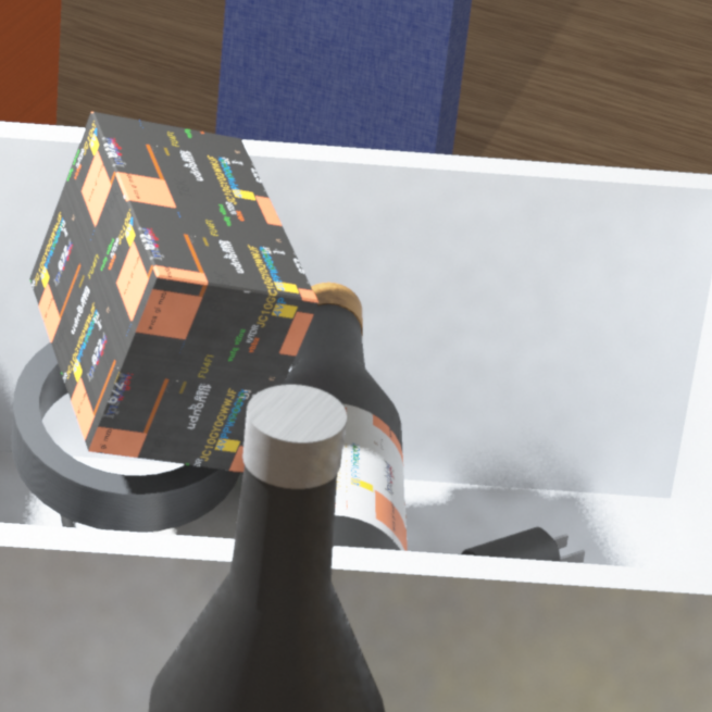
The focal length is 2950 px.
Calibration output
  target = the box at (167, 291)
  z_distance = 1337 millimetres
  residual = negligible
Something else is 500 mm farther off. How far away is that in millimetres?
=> 1837 mm.
